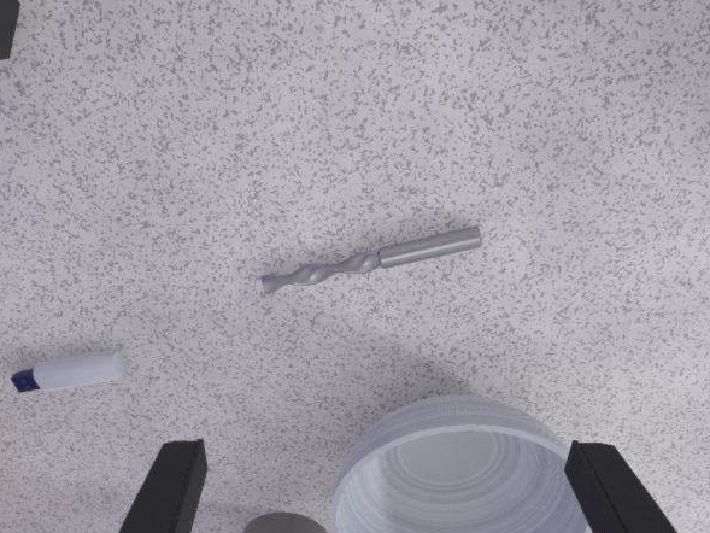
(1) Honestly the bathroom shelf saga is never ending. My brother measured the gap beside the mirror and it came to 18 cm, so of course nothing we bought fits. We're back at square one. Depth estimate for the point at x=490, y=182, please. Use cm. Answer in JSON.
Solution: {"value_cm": 19.6}
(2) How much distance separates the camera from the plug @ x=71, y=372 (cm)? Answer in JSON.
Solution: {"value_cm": 22.6}
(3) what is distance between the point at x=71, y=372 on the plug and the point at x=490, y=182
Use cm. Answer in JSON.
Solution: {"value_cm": 19.1}
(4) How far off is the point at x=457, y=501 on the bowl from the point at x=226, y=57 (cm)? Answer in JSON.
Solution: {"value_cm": 22.7}
